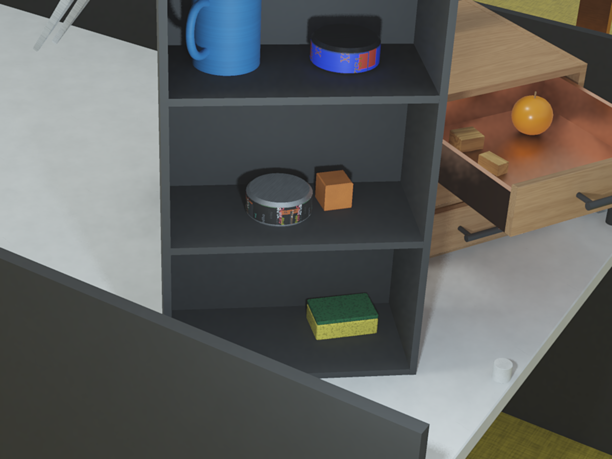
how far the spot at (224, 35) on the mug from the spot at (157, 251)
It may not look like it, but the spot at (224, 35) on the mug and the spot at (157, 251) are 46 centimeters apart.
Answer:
46 centimeters.
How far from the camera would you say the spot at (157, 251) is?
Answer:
162 centimeters.
